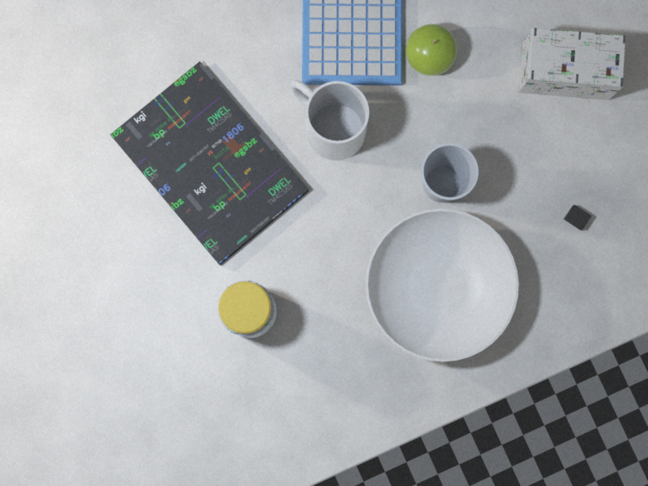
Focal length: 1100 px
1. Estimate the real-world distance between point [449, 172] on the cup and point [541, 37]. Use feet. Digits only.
0.7
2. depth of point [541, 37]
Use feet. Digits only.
4.5
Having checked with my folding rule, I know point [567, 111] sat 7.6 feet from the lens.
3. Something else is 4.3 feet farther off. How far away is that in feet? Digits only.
11.9
